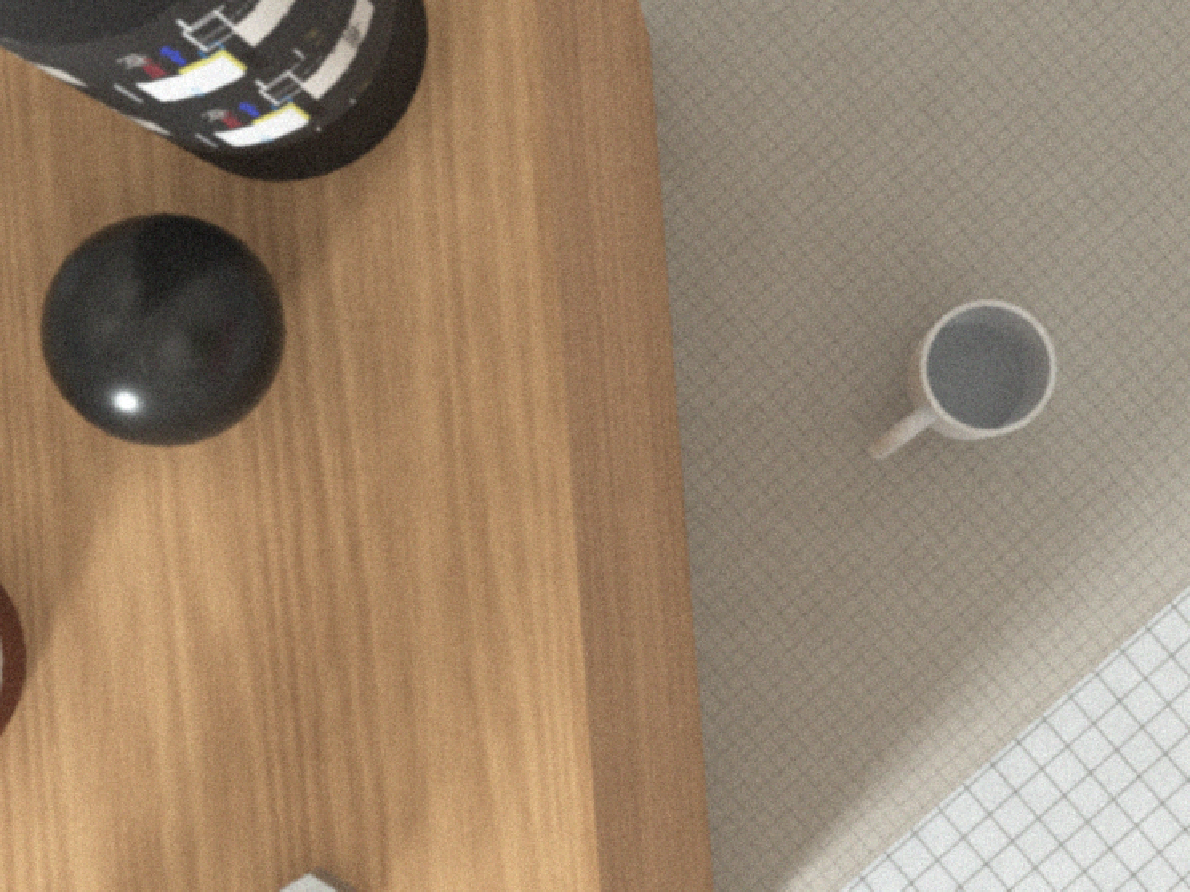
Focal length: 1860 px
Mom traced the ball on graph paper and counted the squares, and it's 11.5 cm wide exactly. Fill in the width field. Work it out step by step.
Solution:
True size ≈ 11.5 cm (from the question)
There's nothing to calculate: the width is 11.5 cm.
